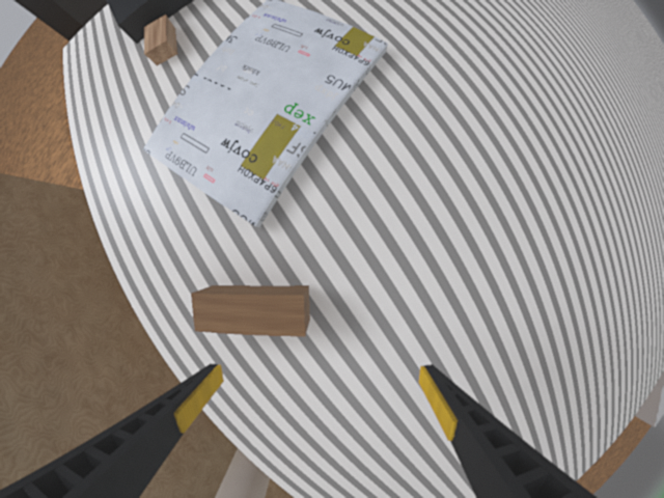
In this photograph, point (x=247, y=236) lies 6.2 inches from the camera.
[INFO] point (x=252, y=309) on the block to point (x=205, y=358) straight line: 2.8 inches
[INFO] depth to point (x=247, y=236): 6.2 inches
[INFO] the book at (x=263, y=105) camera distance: 5.7 inches
